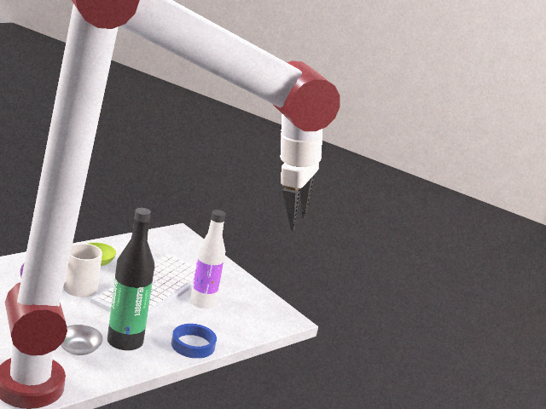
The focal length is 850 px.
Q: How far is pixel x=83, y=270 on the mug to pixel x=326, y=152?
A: approximately 320 cm
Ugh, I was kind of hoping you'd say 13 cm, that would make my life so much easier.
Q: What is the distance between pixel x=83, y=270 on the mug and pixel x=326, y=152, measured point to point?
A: approximately 320 cm
